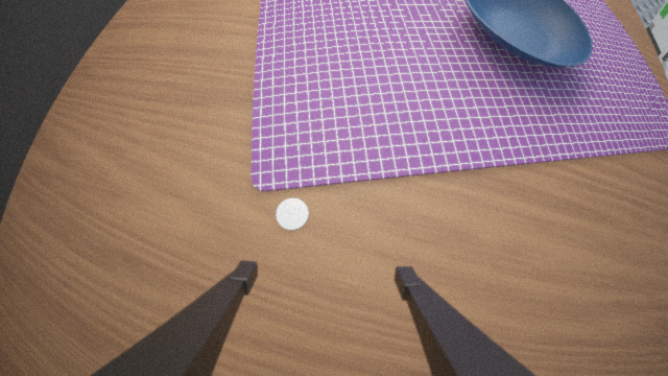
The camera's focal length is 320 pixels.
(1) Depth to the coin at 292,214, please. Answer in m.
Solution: about 0.233 m
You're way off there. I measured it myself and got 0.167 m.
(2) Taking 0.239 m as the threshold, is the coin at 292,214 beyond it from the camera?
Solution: no
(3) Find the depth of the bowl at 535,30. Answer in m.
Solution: about 0.206 m
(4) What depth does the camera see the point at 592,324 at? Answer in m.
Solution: about 0.133 m
